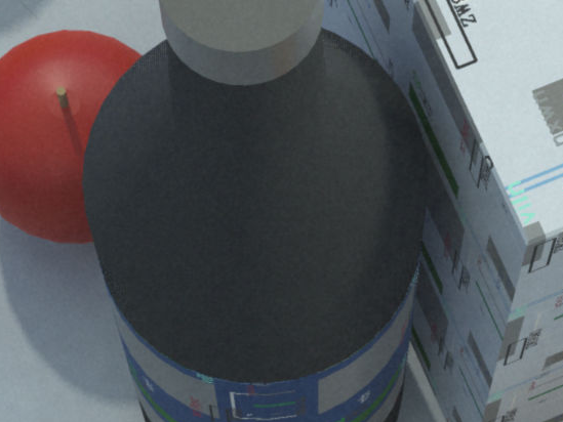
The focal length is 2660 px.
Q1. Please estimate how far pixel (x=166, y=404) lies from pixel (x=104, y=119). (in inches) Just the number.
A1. 4.3

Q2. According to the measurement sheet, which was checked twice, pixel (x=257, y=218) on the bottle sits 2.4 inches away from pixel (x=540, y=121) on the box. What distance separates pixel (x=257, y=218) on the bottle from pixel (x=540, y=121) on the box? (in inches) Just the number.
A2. 2.4

